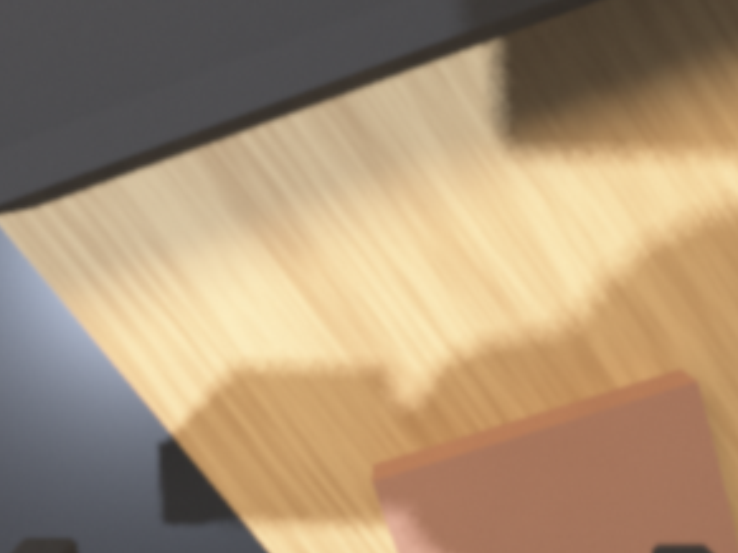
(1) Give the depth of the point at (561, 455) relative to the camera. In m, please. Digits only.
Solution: 0.148
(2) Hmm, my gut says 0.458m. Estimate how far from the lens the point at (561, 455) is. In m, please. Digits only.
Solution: 0.148
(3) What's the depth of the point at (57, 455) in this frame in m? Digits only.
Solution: 0.159
